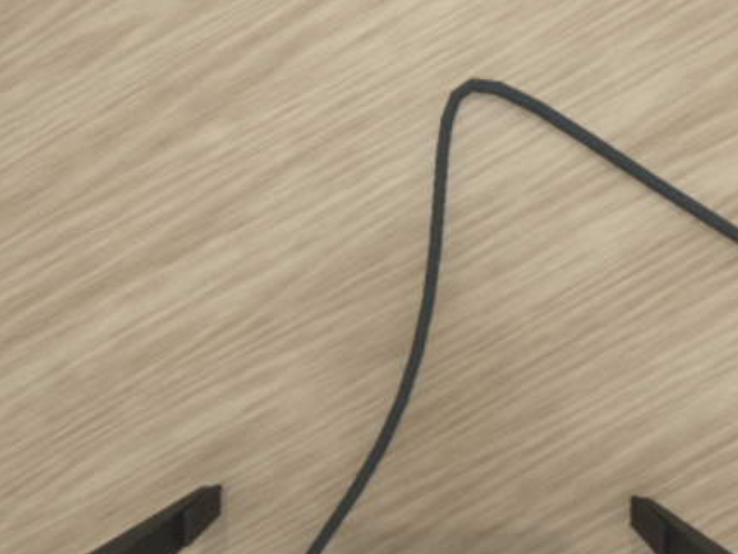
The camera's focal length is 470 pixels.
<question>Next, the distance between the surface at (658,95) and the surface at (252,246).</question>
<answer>113 mm</answer>
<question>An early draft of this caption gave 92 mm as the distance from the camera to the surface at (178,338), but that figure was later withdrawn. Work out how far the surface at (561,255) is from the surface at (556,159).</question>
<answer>25 mm</answer>
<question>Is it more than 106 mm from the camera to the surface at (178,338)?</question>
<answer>yes</answer>
